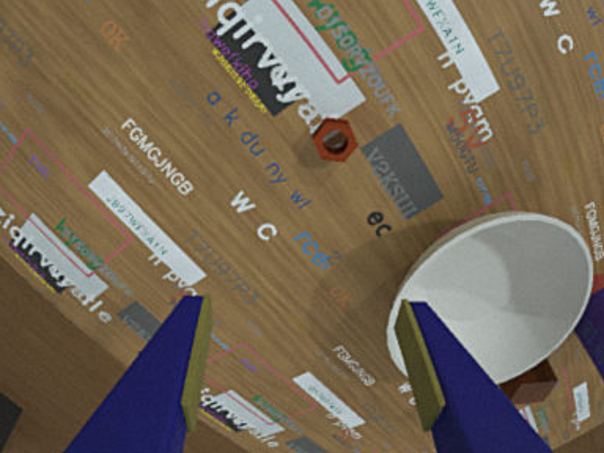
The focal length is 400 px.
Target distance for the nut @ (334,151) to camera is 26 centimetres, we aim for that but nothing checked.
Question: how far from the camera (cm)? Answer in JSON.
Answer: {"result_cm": 19.6}

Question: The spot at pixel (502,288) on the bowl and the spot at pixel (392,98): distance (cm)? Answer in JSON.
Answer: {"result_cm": 14.6}

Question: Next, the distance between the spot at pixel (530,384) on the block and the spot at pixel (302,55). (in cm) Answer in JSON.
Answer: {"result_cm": 28.1}

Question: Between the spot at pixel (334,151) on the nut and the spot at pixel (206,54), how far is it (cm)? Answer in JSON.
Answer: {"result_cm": 7.8}

